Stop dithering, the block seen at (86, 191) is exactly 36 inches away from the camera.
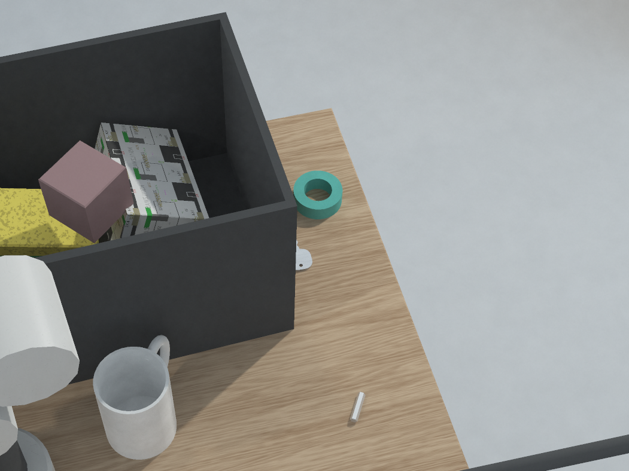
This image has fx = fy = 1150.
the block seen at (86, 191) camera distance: 36 inches.
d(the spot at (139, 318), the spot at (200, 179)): 9 inches.
